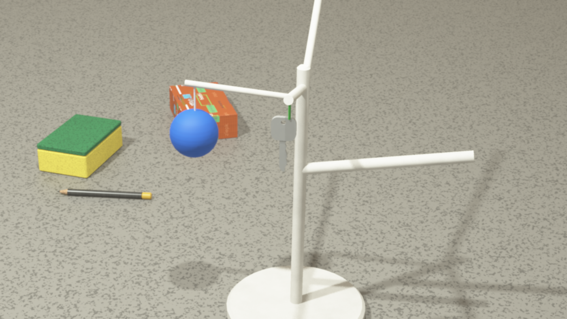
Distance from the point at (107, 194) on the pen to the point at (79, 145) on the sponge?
82 mm.
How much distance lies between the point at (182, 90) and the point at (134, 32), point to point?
371 mm.
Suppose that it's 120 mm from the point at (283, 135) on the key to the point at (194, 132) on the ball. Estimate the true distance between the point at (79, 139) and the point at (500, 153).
562 mm.
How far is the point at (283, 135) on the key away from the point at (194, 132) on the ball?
120 mm.
